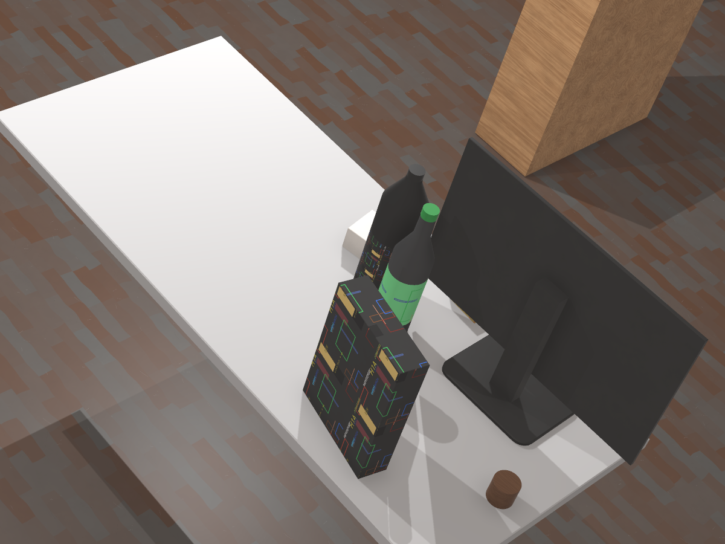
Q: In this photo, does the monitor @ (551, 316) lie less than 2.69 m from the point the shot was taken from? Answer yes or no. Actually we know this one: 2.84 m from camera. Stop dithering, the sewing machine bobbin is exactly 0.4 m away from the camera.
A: No
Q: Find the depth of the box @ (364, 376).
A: 2.71 m.
